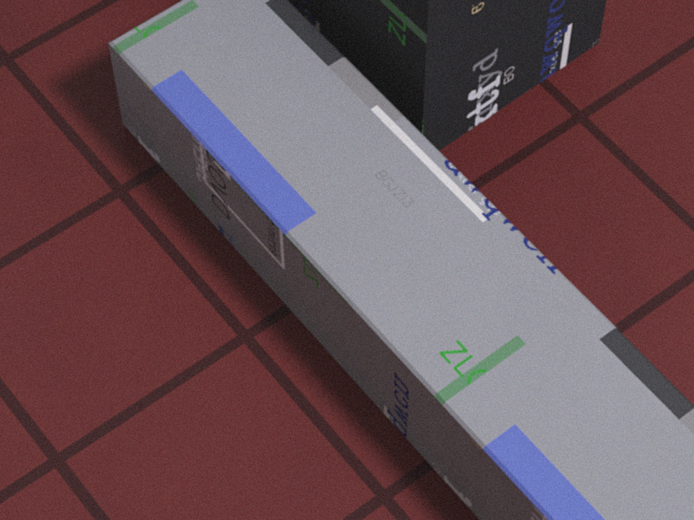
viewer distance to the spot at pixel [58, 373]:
46.1 cm.
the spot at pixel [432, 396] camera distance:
41.8 cm.
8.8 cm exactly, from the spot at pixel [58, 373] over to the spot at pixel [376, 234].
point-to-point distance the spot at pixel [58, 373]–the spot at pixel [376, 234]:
8.8 cm.
